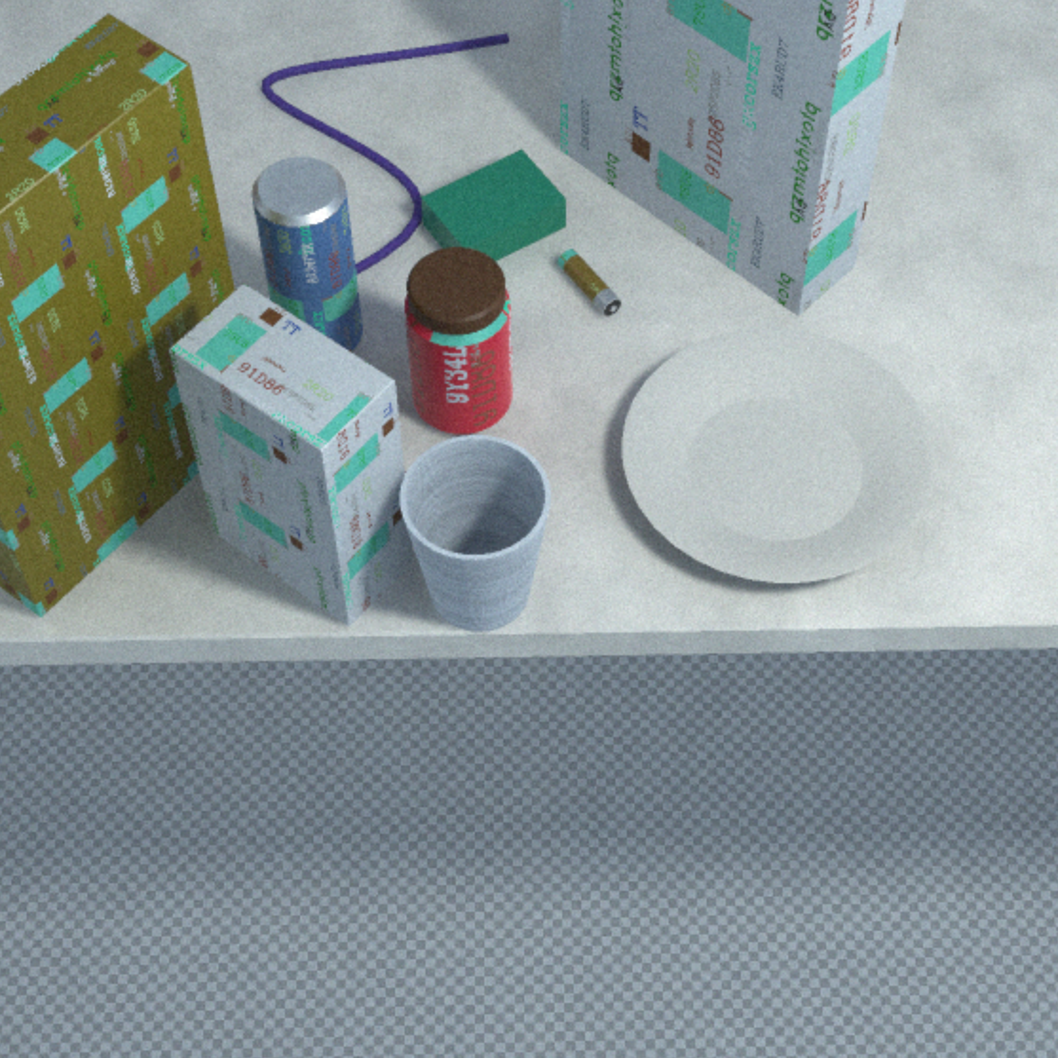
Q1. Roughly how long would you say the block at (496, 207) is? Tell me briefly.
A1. It's about 8.3 cm long.

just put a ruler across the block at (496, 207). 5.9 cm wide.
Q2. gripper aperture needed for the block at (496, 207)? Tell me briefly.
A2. Based on your figure, 5.9 cm.

